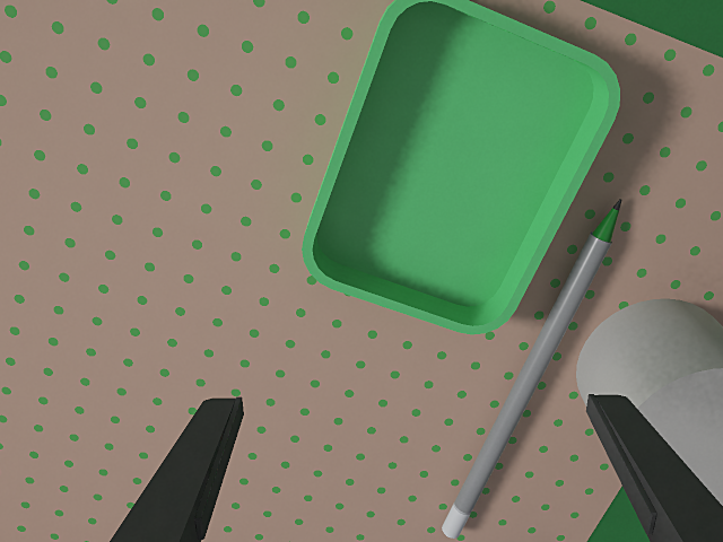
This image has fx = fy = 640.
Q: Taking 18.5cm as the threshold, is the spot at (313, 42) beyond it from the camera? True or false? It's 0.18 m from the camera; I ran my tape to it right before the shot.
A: false
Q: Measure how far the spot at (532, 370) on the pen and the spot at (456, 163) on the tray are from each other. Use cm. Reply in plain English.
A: 7.5cm
